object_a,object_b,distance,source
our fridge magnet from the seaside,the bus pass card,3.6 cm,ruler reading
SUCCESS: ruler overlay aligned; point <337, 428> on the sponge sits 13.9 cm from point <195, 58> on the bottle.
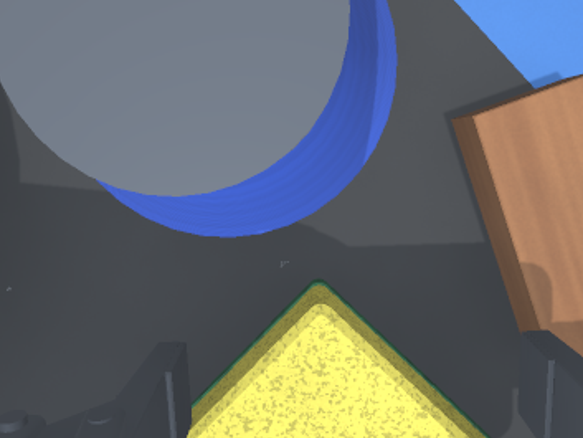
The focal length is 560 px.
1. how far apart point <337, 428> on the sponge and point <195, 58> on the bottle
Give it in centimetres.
13.9 cm.
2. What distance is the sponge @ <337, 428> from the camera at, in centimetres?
Around 17.2 cm.
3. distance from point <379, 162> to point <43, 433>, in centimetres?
Around 12.9 cm.
